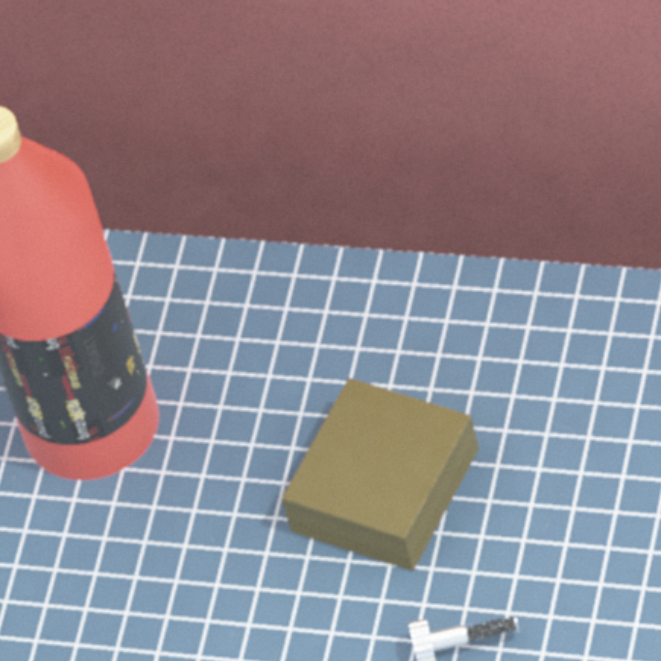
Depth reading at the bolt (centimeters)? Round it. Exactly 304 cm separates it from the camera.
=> 304 cm
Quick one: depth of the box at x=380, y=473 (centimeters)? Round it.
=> 309 cm
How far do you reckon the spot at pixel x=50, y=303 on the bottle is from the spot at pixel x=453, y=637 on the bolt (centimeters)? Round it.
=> 32 cm
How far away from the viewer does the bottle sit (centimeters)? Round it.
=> 303 cm
